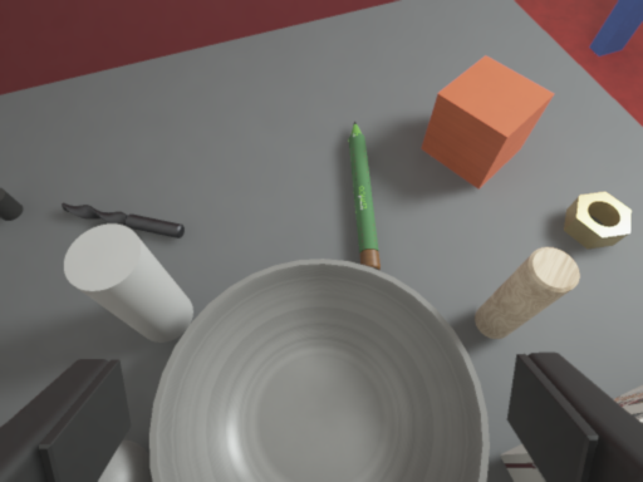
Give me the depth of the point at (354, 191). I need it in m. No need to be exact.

0.29

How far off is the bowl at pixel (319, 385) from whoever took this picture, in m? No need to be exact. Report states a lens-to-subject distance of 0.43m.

0.43

